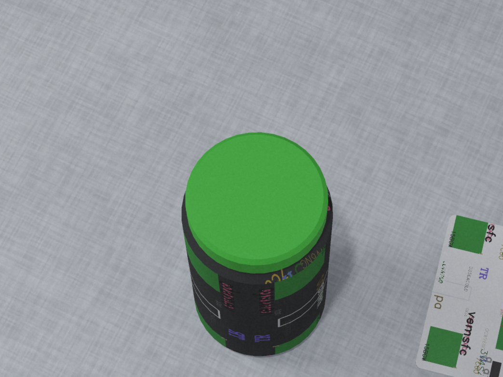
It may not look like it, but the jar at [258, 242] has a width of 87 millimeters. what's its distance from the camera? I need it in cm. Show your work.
Actual span = 8.7 cm (as stated)
Edge pixels: (185, 244), (330, 244)
Span in pixels = 330 - 185 = 145 px
Focal length ≈ 1590 px
Distance = focal length · actual span / span in pixels = 1590 · 8.7 / 145 = 95.4 cm
